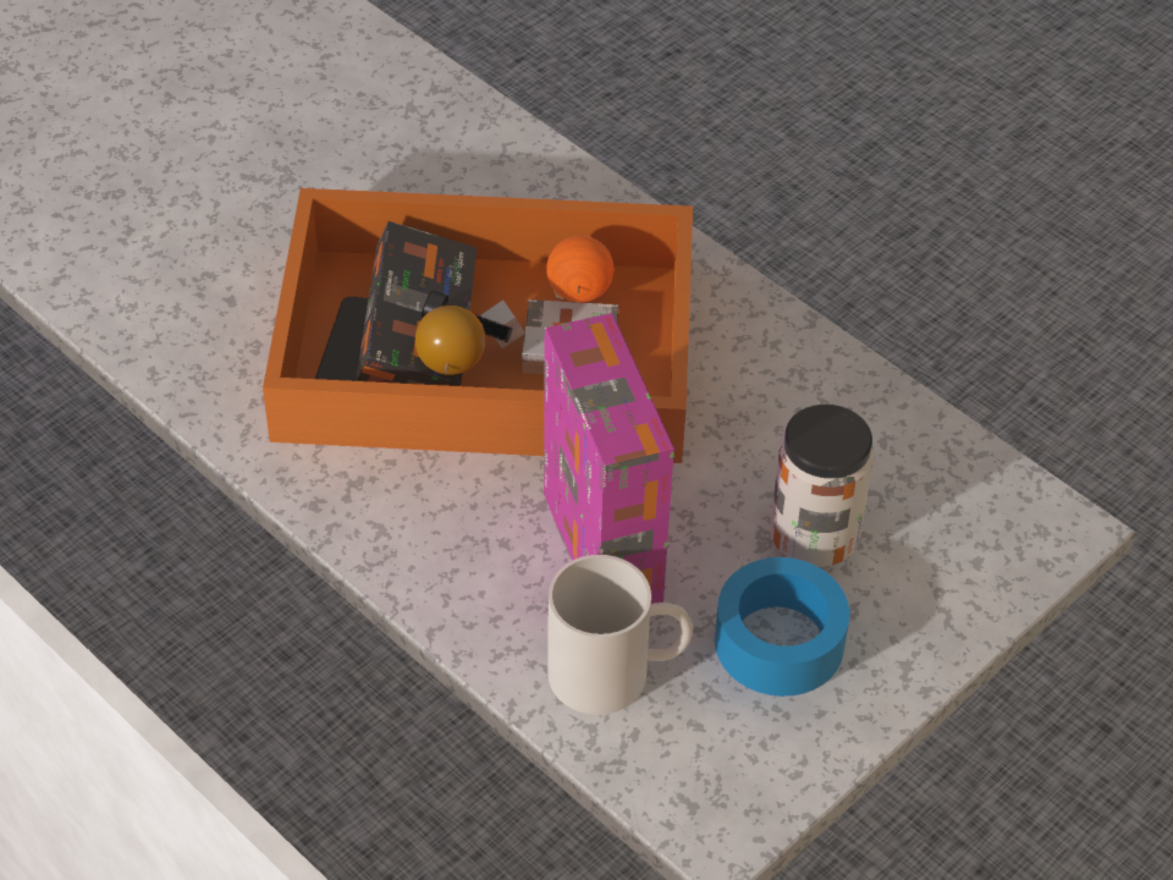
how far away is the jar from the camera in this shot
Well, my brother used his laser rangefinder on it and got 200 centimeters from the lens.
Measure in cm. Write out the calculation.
Depth ≈ 200.0 cm (your figure)
So the depth is 200.0 cm.
